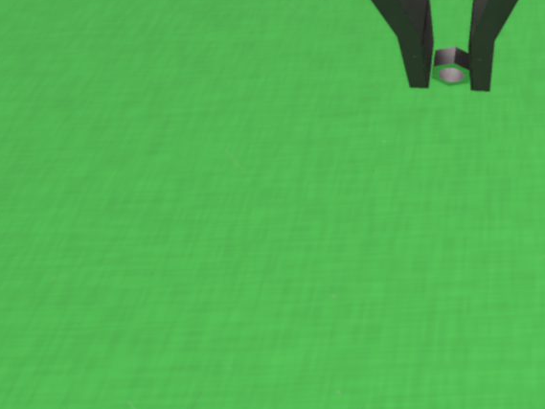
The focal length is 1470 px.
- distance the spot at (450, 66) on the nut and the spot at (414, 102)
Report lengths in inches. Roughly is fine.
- 23 inches.
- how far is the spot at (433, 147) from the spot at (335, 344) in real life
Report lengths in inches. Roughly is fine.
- 9 inches.
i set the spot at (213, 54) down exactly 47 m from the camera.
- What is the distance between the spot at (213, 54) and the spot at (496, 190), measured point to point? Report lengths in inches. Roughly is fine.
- 14 inches.
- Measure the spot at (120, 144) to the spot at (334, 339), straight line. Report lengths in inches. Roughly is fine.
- 13 inches.
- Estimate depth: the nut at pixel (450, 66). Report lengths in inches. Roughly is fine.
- 19 inches.
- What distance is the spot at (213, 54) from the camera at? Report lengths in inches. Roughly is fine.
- About 47 inches, going by the photo. Is 47 m a typo?
